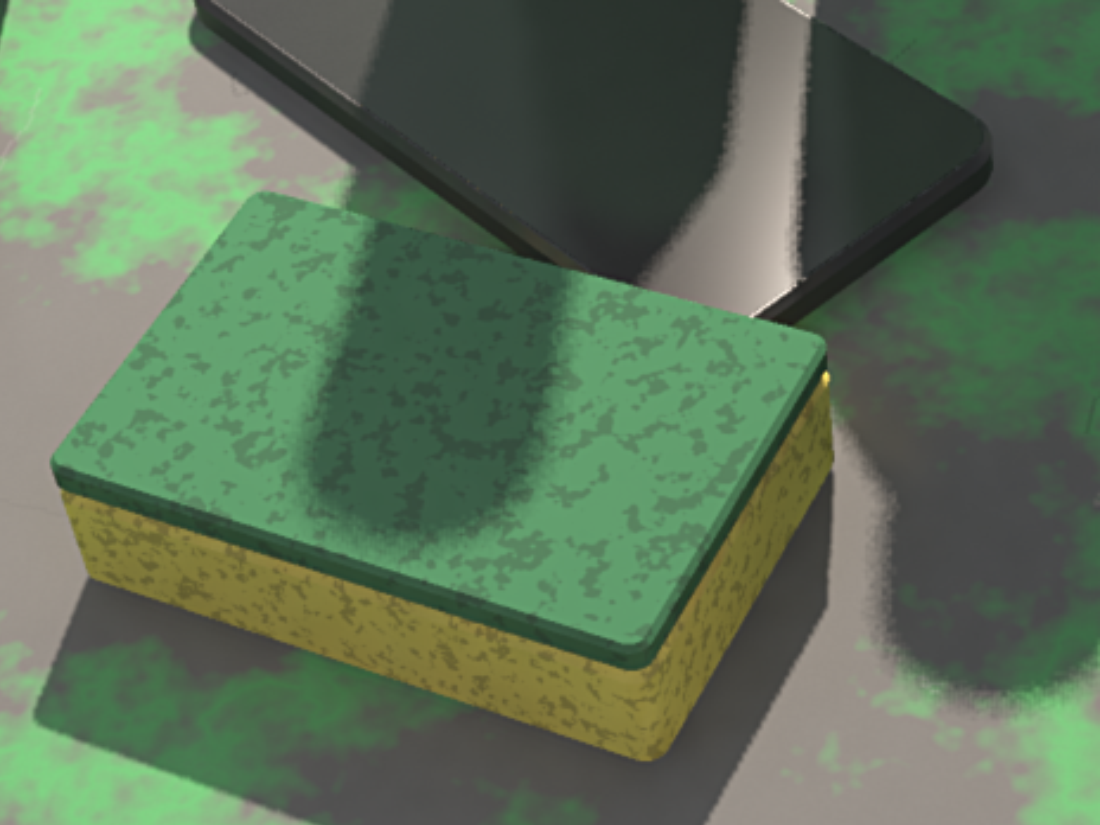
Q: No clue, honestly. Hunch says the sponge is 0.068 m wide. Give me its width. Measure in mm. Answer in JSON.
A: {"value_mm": 72}
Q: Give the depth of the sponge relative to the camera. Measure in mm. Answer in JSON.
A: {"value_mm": 487}
